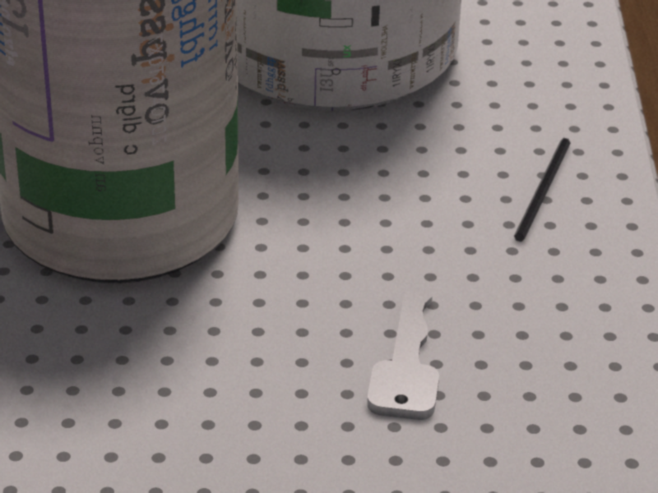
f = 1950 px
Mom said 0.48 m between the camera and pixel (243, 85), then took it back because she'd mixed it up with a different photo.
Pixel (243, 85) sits 0.67 m from the camera.
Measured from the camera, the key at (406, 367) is 0.56 m away.
